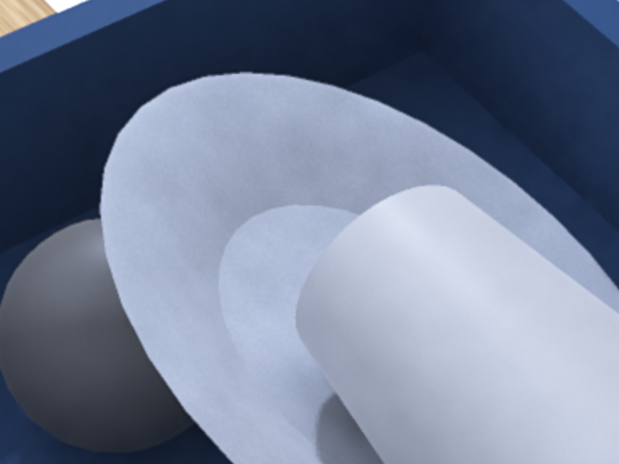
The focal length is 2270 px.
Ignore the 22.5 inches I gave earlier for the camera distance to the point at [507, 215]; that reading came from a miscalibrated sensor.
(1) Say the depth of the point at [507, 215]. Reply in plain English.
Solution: Around 27.4 inches.
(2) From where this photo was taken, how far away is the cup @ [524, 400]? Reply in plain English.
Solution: I'd say 20.8 inches.
